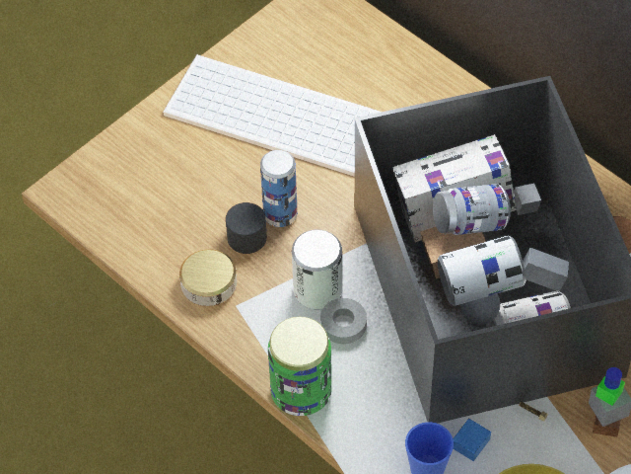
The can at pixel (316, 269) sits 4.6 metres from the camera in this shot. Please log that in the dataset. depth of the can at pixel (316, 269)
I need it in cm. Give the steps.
Depth ≈ 460.0 cm (as stated)
No estimate is needed, so the answer is 460.0 cm.
